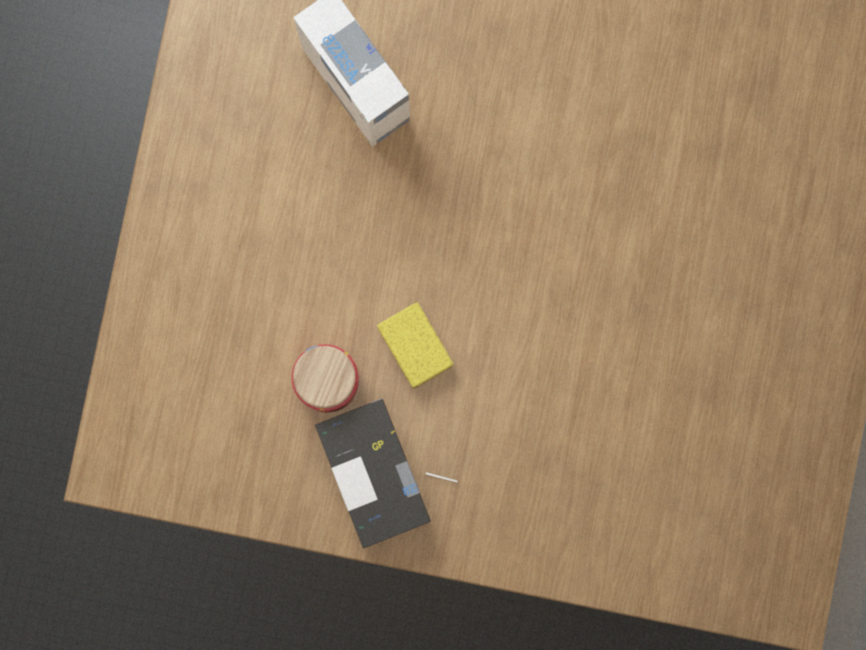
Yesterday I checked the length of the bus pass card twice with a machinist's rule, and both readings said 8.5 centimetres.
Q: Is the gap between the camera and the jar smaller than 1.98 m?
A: Nope
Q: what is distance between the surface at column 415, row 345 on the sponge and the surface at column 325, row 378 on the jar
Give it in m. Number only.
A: 0.14
